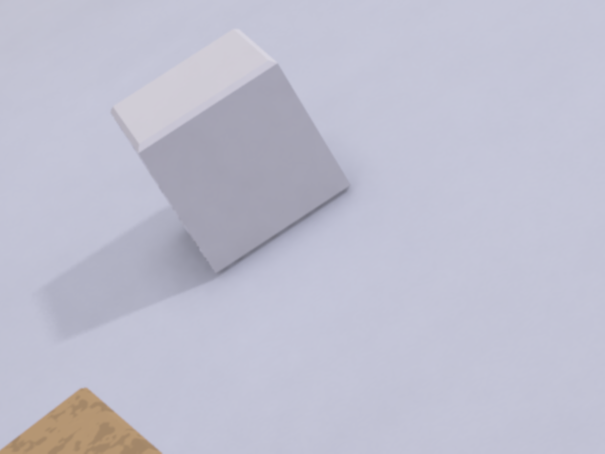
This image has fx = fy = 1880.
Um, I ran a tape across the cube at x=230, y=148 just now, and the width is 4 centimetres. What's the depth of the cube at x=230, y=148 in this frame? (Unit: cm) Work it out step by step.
Actual size ≈ 4.0 cm (as stated)
Opposite edges: (162, 192), (301, 103)
Apparent size = √((301 - 162)² + (192 - 103)²) = 165 px
Distance = focal length · actual size / apparent size = 1880 · 4.0 / 165 = 45.6 cm
